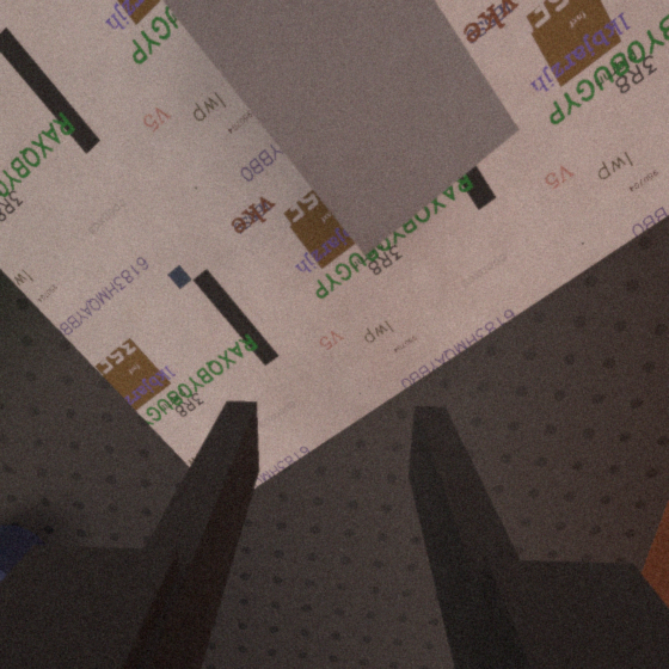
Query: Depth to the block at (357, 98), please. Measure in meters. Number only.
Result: 0.06
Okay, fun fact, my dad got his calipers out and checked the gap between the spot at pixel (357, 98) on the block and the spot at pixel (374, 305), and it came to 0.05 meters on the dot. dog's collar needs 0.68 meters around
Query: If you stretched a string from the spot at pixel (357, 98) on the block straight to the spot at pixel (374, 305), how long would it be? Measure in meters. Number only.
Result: 0.05
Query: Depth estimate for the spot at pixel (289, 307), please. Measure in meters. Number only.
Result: 0.11
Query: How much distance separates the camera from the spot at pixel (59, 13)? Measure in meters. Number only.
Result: 0.09
